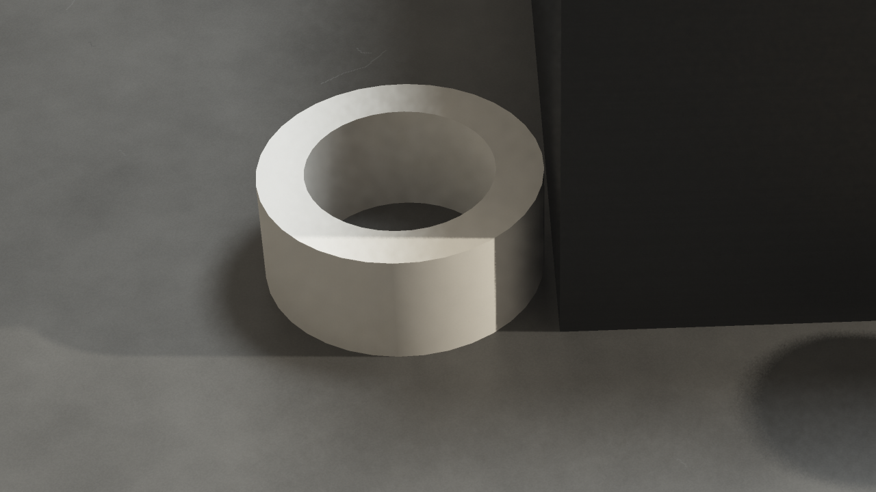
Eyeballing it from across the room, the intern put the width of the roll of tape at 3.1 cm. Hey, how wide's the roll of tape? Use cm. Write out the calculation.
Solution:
Distance from the camera ≈ 86.0 cm
Edges: (260, 220), (543, 220)
Size in pixels = 543 − 260 = 283 px
Focal length ≈ 2200 px
Physical size = distance from the camera × size in pixels ÷ focal length = 86.0 × 283 ÷ 2200 = 11.1 cm
